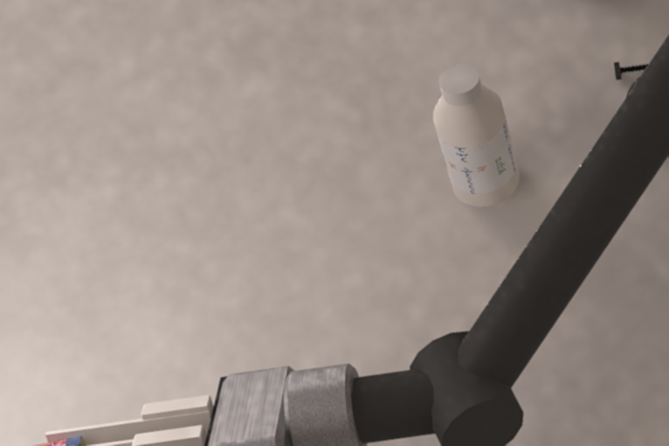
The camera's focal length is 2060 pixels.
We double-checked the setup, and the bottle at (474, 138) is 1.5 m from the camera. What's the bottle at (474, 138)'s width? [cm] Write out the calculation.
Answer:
Depth ≈ 150.0 cm (given)
Endpoints: (440, 143), (508, 126)
Span in pixels = √((508 - 440)² + (143 - 126)²) = 70 px
Actual span = depth · span in pixels / focal length = 150.0 · 70 / 2060 = 5.1 cm
